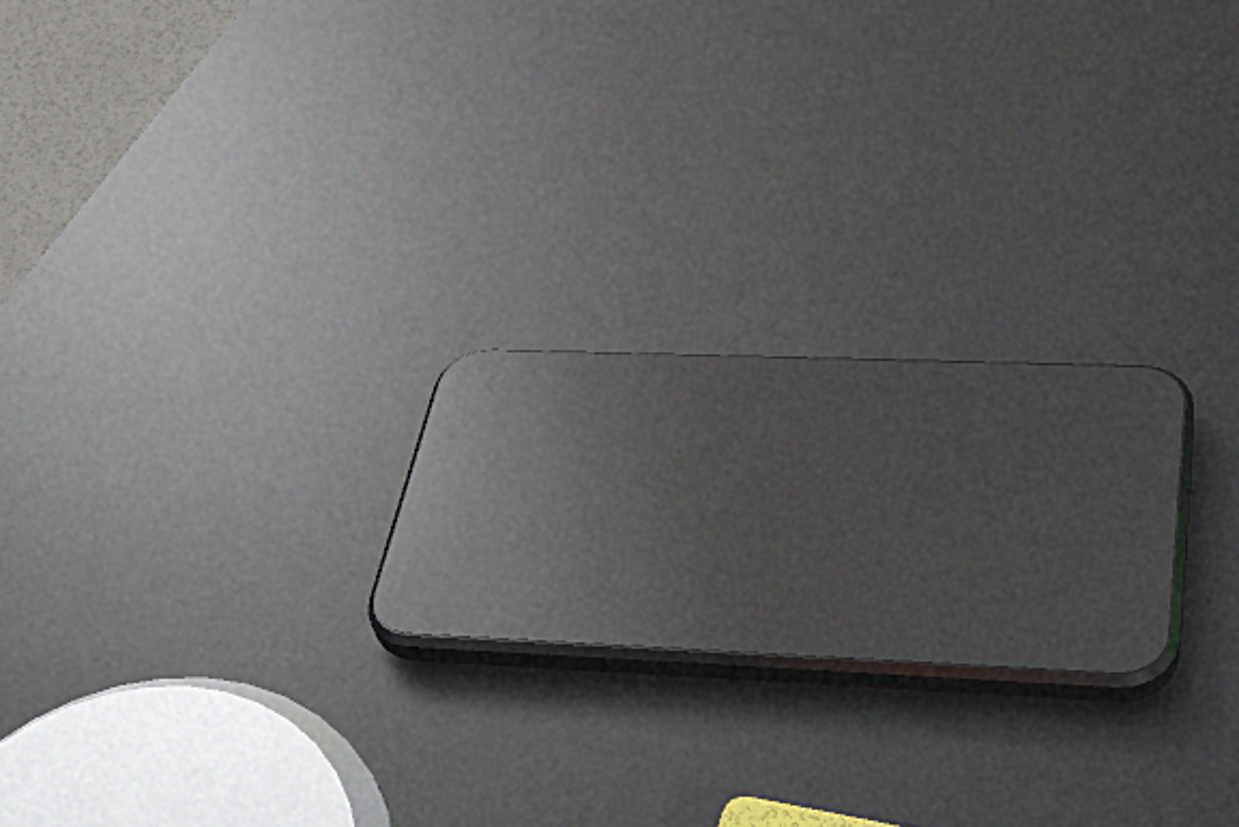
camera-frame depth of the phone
46.1 cm.
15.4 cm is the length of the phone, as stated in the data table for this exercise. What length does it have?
15.4 cm.
